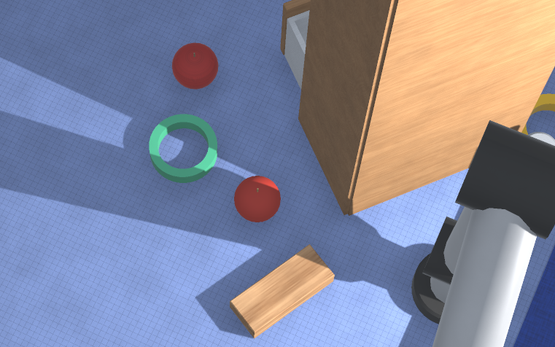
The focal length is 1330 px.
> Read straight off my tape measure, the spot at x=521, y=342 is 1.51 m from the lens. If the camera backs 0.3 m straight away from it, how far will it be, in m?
That comes to 1.81 m.
